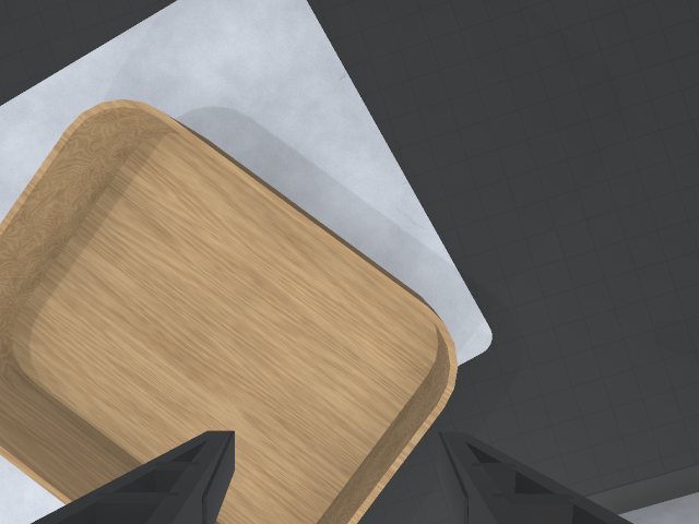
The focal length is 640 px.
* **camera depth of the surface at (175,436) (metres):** 0.415
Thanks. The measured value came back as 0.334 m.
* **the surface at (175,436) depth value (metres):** 0.334
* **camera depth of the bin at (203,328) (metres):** 0.332
